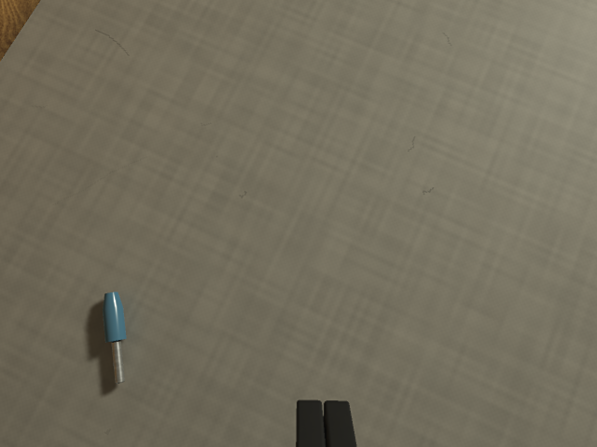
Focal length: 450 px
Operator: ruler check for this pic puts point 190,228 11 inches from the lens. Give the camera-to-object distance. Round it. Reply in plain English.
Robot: Point 190,228 has a depth from the camera of 11 inches.
